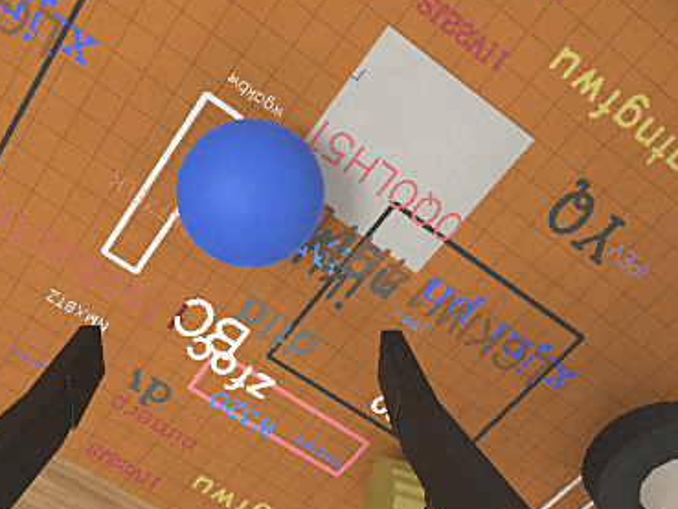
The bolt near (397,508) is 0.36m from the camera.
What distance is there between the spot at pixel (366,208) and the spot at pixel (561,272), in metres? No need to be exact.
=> Straight line: 0.13m.
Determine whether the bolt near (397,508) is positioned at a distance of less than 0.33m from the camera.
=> No
